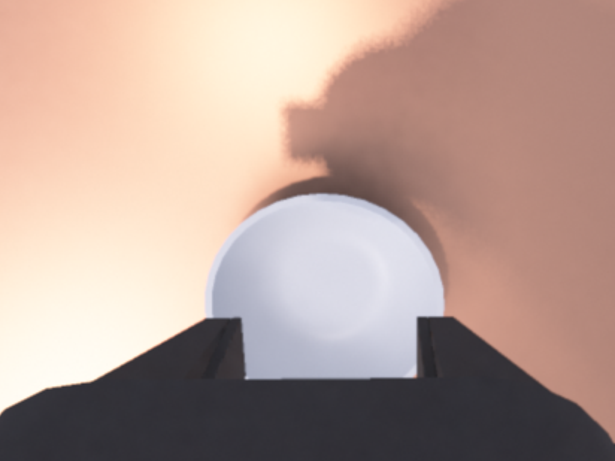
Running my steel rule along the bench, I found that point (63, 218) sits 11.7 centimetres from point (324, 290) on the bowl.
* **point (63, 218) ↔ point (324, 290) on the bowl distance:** 11.7 centimetres
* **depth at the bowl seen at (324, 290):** 32.3 centimetres
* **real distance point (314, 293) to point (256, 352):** 3.7 centimetres
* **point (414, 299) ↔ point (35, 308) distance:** 17.1 centimetres
